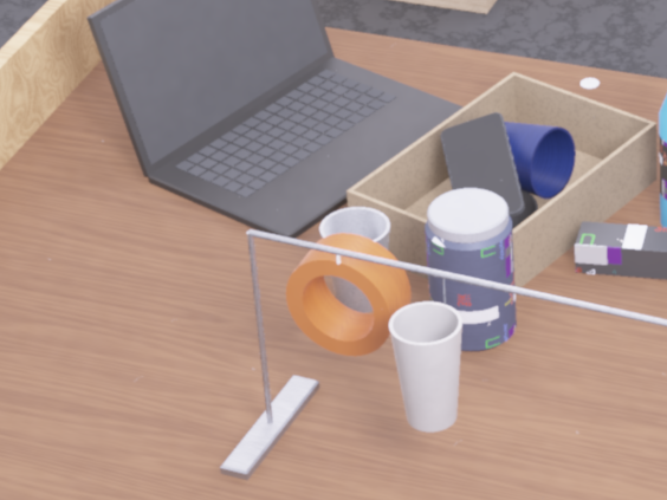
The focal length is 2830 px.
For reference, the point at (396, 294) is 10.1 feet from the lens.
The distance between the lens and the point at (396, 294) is 10.1 feet.
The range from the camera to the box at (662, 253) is 11.2 feet.
